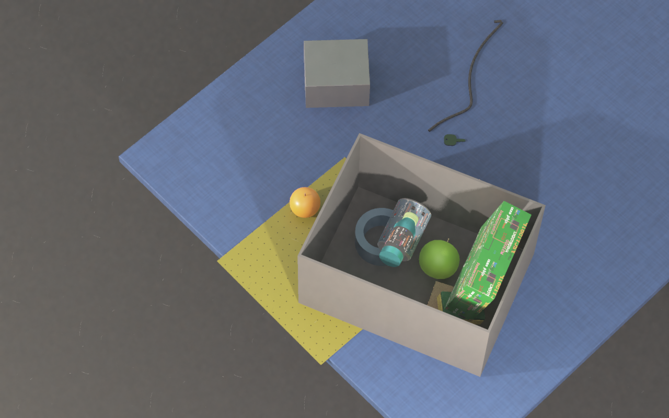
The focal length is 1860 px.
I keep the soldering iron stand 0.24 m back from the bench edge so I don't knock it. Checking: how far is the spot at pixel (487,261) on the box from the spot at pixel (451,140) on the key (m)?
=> 0.5
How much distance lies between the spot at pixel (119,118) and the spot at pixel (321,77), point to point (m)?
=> 1
